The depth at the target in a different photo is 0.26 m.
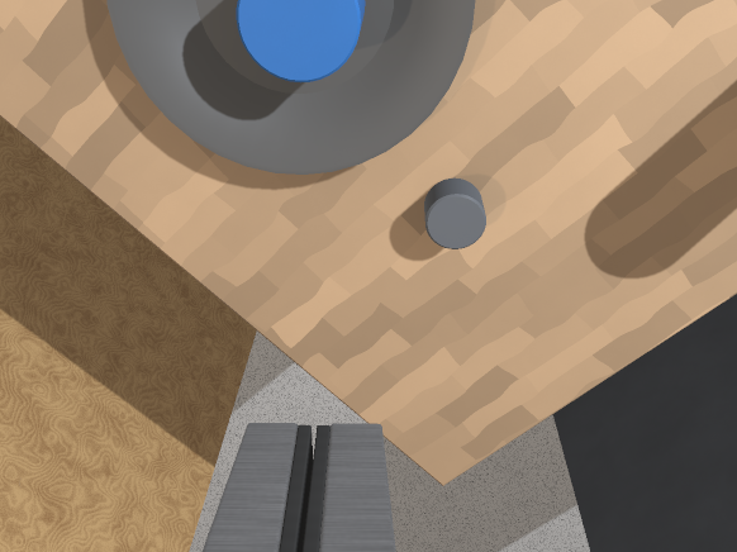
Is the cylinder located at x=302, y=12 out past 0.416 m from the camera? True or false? false
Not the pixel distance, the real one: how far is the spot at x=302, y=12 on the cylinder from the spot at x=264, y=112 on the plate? 0.076 m
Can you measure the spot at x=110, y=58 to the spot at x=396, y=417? 0.274 m
